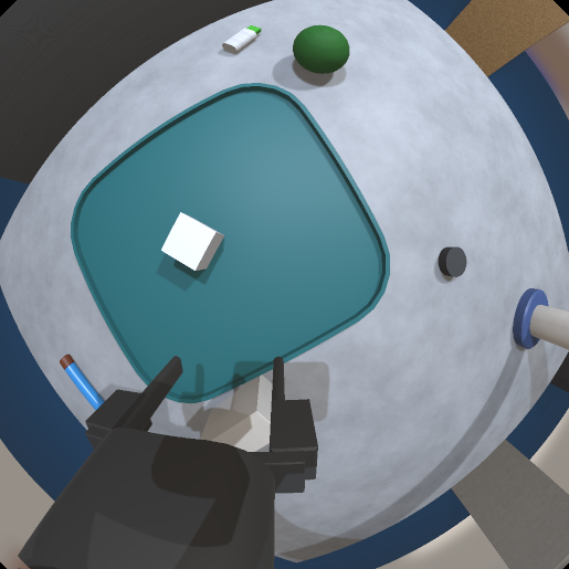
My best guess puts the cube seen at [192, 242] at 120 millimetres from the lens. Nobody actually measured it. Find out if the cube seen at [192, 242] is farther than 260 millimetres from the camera no
